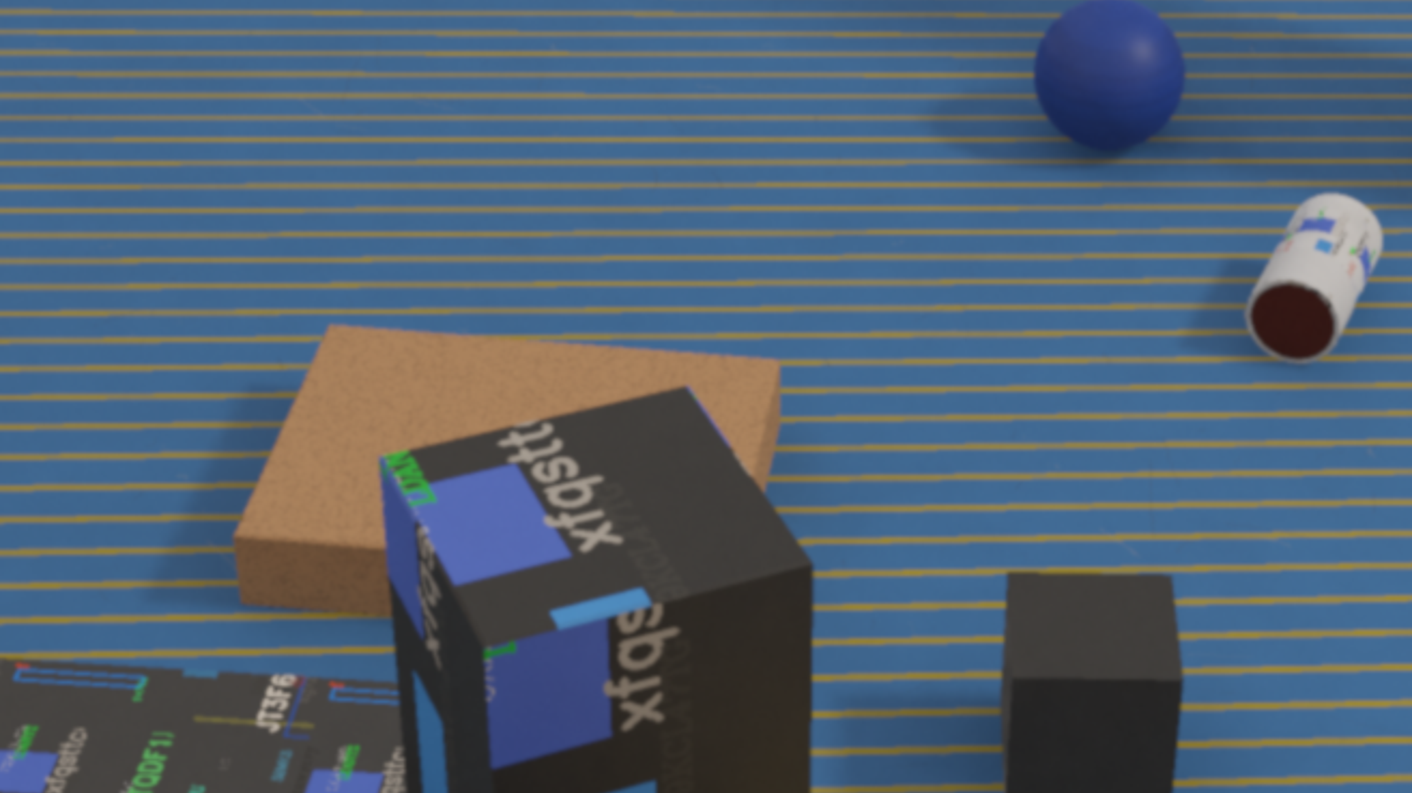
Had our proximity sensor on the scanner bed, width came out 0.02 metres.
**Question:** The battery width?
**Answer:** ~0.032 metres

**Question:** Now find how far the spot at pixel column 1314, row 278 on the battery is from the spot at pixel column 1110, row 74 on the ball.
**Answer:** ~0.136 metres

